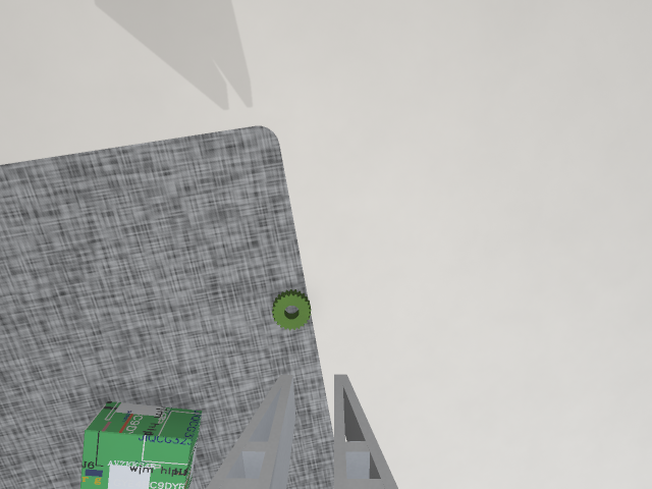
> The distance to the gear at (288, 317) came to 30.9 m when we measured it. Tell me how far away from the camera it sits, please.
I think there's been a mix-up: it looks like 30.9 centimetres, not 30.9 m.
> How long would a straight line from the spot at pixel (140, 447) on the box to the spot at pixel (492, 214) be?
~40.3 centimetres.
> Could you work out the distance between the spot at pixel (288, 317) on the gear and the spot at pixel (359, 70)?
~23.5 centimetres.
